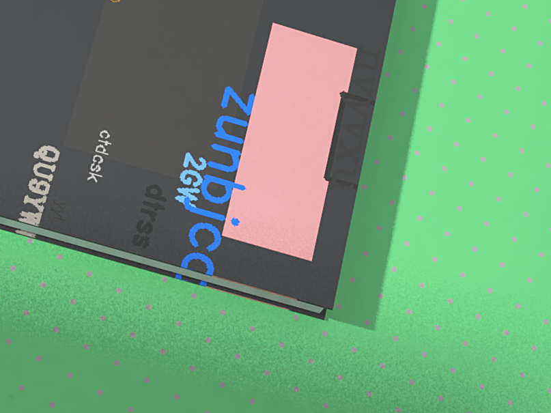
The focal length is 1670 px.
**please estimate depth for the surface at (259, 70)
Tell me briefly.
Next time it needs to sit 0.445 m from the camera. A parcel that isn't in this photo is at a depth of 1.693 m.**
Roughly 0.548 m from the viewpoint.

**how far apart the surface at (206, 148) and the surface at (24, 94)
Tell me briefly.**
The distance is about 0.06 m.

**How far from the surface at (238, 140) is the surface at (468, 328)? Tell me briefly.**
Roughly 0.096 m.

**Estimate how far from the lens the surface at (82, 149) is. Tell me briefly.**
It's roughly 0.523 m from the lens.

